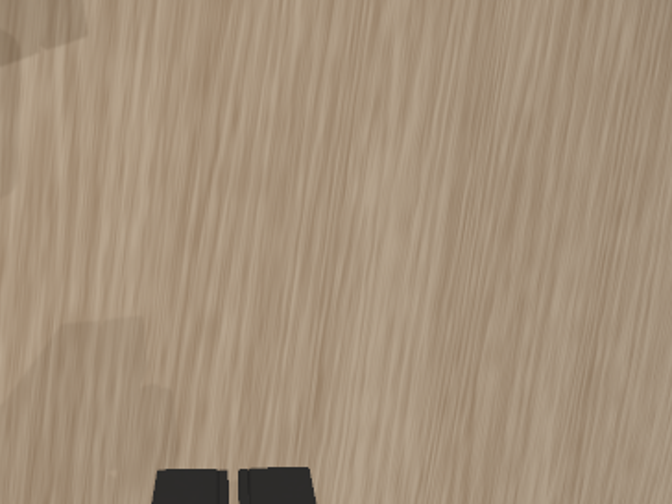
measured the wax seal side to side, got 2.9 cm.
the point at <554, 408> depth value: 25.2 cm
